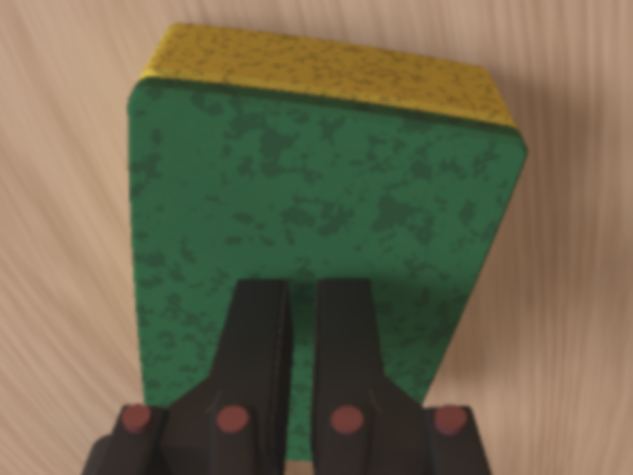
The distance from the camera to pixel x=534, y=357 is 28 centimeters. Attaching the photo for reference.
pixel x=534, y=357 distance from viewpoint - 28 centimeters
